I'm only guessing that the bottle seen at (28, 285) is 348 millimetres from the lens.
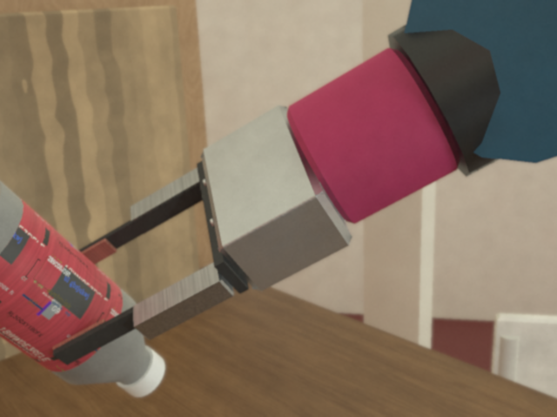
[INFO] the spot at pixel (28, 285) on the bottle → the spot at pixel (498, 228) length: 2559 millimetres.
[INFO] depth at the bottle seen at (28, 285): 303 millimetres.
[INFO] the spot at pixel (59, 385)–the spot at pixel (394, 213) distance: 613 millimetres.
